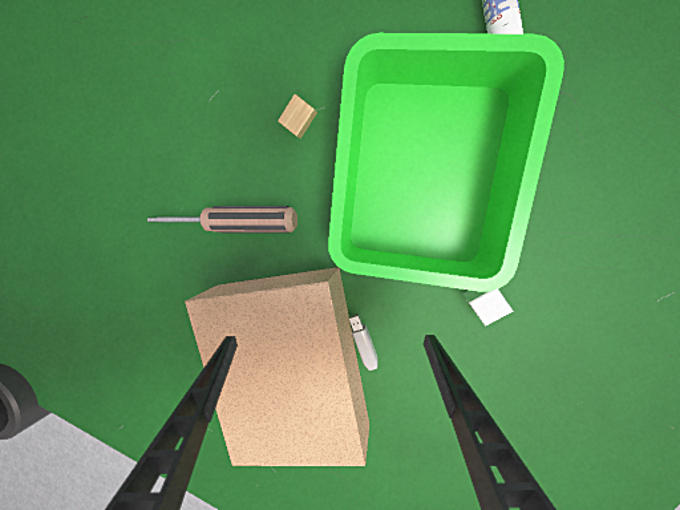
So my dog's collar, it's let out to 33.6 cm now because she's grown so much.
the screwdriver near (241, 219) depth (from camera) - 22.3 cm.
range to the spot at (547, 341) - 21.9 cm.
